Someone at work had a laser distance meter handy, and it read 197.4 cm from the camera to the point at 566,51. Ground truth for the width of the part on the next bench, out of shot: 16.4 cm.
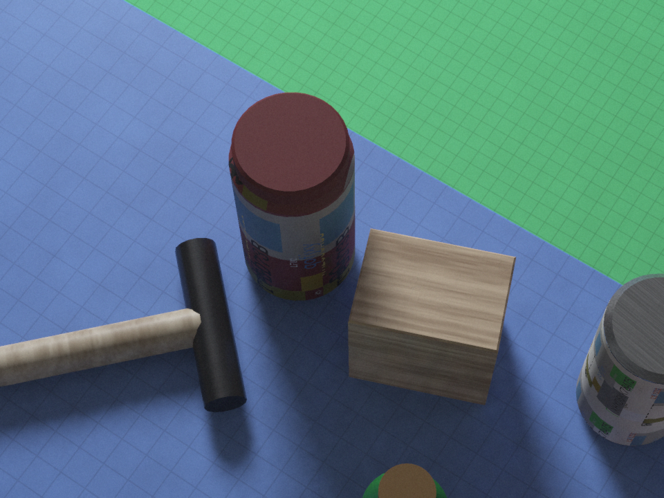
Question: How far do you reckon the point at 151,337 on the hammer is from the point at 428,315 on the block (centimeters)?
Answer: 18.5 cm

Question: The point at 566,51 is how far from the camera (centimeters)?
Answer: 197.4 cm

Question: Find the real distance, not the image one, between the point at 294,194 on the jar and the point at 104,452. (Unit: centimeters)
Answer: 21.9 cm

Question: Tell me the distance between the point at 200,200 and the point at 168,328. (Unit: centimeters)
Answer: 10.7 cm

